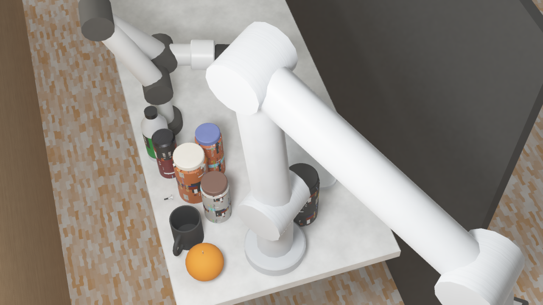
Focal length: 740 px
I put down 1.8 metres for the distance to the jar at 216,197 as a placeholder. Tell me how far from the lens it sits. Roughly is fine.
About 1.6 metres from the camera.
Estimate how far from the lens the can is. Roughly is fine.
1.7 metres.
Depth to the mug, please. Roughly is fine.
Roughly 1.7 metres.
